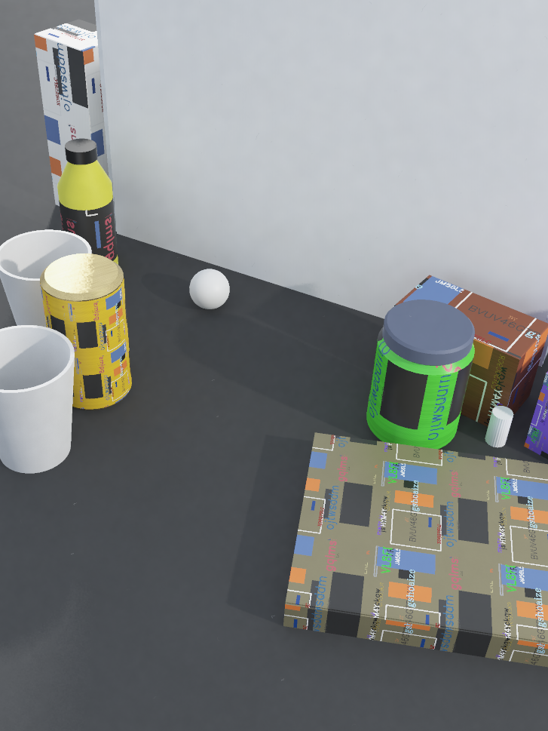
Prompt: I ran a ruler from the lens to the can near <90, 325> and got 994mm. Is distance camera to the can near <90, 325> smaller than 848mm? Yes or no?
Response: No

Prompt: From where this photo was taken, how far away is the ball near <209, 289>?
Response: 1210mm

